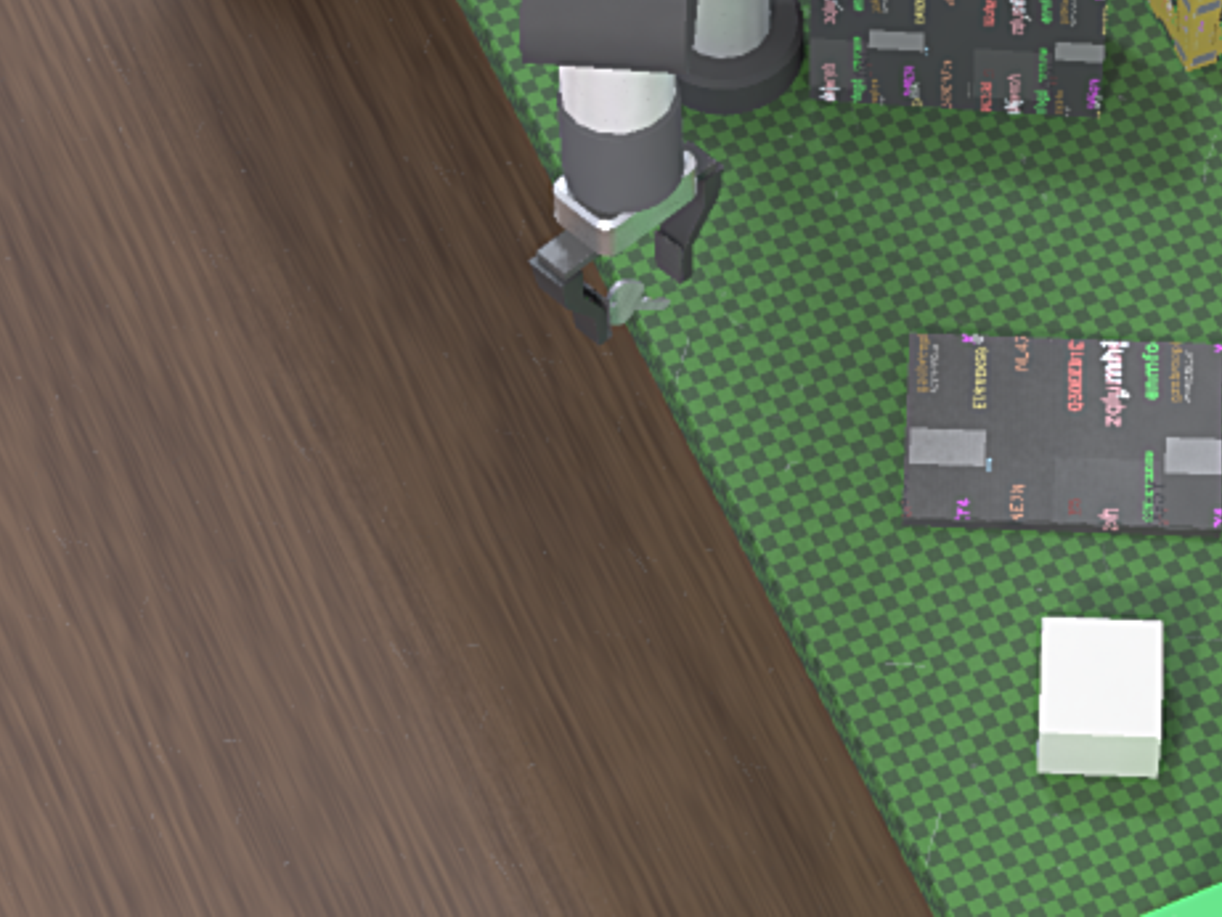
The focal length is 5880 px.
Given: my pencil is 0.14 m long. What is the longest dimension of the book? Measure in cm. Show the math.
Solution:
Distance ≈ 339.5 cm
Edge pixels: (908, 429), (1220, 441)
Apparent span = √((1220 - 908)² + (441 - 429)²) = 312 px
Actual span = distance · apparent span / focal length = 339.5 · 312 / 5880 = 18.0 cm
